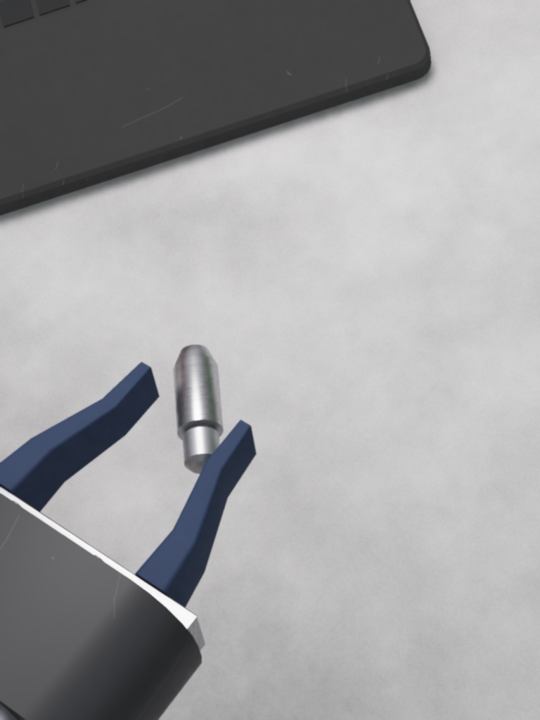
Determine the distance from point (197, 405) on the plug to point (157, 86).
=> It's about 25.1 centimeters.
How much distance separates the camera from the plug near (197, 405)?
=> The plug near (197, 405) sits about 47.2 centimeters away.
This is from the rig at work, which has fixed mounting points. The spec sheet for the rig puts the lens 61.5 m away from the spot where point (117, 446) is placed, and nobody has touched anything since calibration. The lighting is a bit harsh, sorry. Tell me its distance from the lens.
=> About 61.5 centimeters, going by the photo. Is 61.5 m a typo?
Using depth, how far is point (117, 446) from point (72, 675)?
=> Looks like 21.7 centimeters.
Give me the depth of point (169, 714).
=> Estimated at 56.5 centimeters.
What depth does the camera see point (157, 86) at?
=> Approximately 67.4 centimeters.
